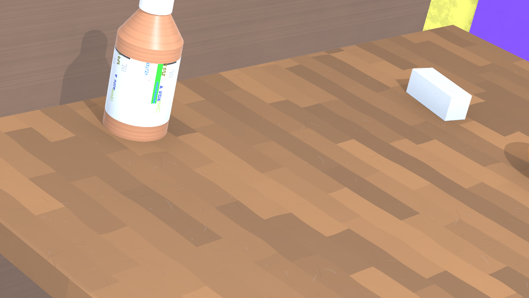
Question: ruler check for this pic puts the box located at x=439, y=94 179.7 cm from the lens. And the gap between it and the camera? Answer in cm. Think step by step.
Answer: Depth ≈ 179.7 cm (from the question)
No estimate is needed, so the answer is 179.7 cm.
